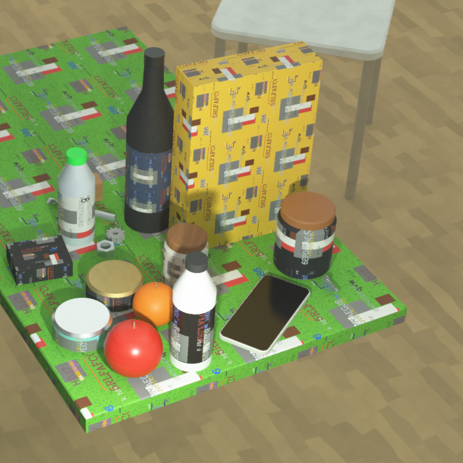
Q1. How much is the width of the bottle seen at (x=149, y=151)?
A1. 0.2 ft.

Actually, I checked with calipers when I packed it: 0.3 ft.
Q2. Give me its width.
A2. 0.3 ft.

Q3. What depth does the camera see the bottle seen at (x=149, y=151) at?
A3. 9.1 ft.

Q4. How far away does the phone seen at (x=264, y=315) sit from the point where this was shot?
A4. 8.9 ft.

